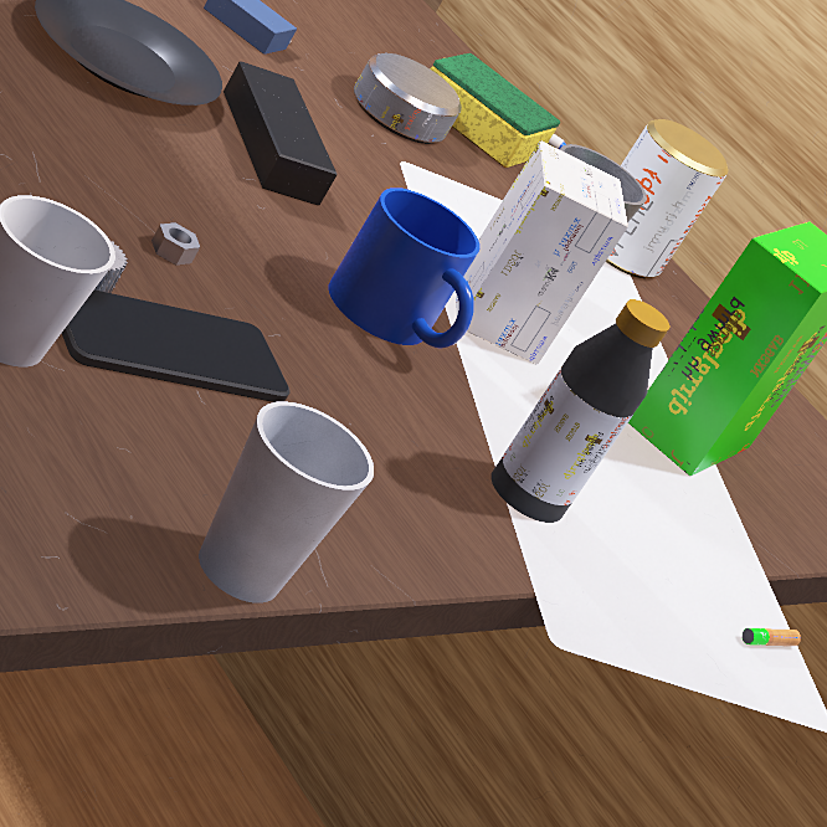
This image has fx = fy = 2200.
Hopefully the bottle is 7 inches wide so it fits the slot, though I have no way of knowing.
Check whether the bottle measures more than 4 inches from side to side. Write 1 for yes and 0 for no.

0

